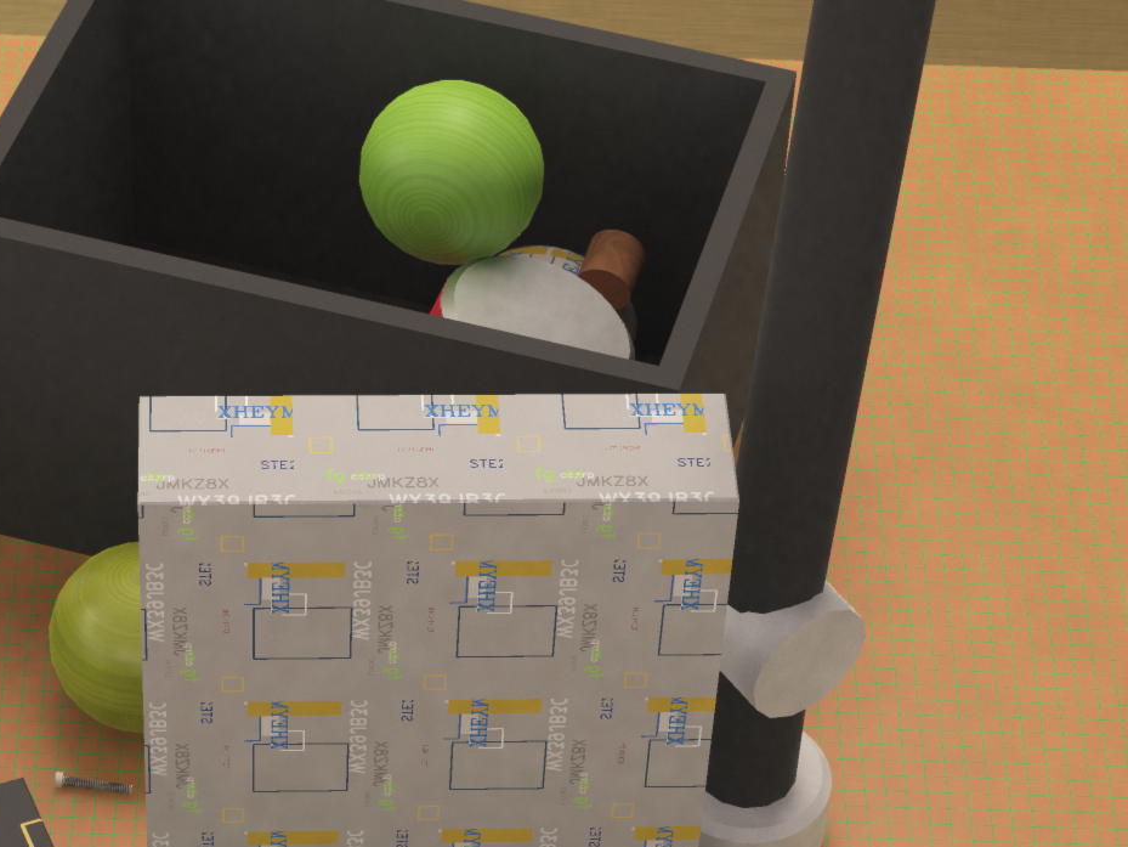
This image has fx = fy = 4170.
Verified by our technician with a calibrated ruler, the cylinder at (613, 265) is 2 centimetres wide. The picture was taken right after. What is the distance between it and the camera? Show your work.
Real size ≈ 2.0 cm (your figure)
Opposite edges: (586, 257), (637, 277)
Size in pixels = √((637 − 586)² + (277 − 257)²) = 55 px
Distance = focal length × real size / size in pixels = 4170 × 2.0 / 55 = 151.6 cm
